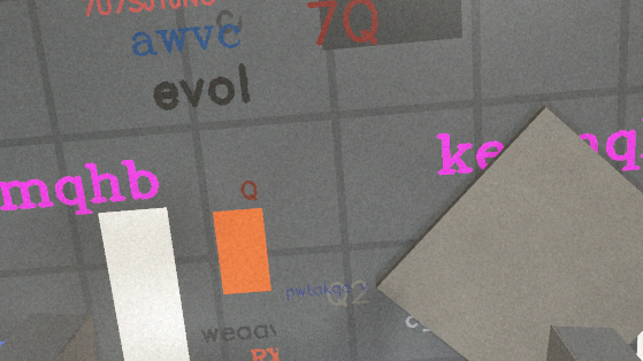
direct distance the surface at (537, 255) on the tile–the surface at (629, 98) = 2 inches.
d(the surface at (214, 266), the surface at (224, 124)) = 2 inches.
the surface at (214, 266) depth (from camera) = 9 inches.
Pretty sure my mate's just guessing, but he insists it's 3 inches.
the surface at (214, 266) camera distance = 9 inches.
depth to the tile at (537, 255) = 9 inches.
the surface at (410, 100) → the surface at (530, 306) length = 3 inches.
